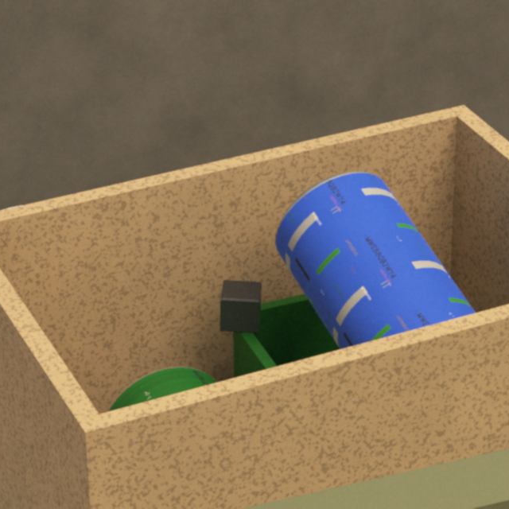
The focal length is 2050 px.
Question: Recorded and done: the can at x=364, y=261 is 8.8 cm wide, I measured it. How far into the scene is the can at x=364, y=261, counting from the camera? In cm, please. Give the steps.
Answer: Real size = 8.8 cm, as given
Edge pixels: (310, 302), (419, 232)
Apparent size = √((419 − 310)² + (302 − 232)²) = 130 px
Depth = focal length × real size ÷ apparent size = 2050 × 8.8 ÷ 130 = 138.8 cm
